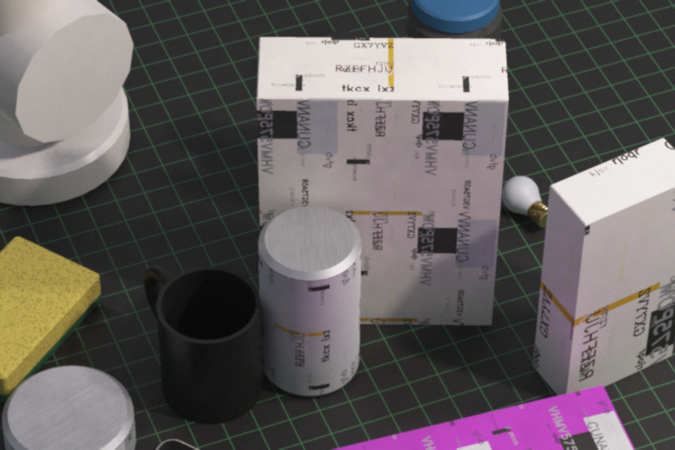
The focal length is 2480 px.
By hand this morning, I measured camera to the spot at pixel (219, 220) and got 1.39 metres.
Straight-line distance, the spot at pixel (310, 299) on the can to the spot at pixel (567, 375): 0.14 metres.
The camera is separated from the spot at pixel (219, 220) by 1.39 metres.
